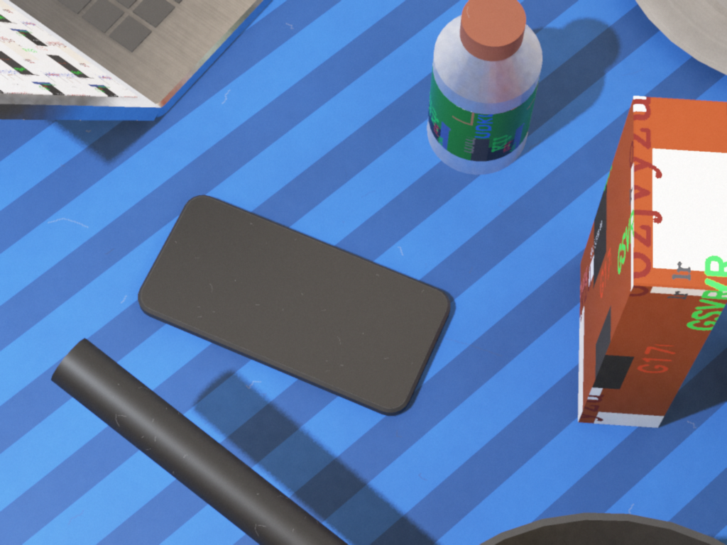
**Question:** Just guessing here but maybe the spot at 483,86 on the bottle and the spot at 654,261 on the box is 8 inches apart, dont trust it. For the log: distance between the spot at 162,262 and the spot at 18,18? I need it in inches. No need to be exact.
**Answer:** about 6 inches

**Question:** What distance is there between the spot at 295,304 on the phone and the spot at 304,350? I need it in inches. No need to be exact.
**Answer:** about 1 inch

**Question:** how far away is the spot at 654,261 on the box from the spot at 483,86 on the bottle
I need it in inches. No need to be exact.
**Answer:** about 7 inches

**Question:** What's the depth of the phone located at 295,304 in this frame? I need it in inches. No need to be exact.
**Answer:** about 32 inches

